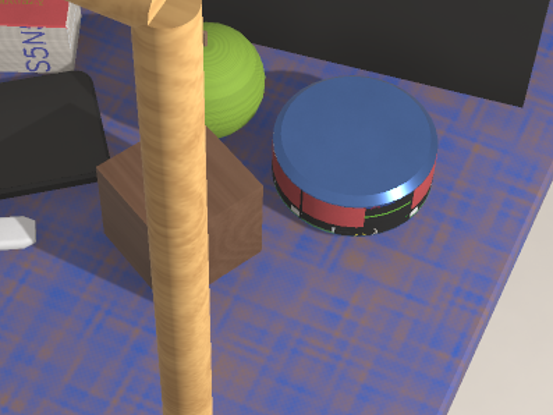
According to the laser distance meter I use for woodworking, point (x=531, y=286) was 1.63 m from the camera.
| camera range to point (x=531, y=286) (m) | 1.63 |
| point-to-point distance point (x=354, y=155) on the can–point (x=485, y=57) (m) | 0.11 |
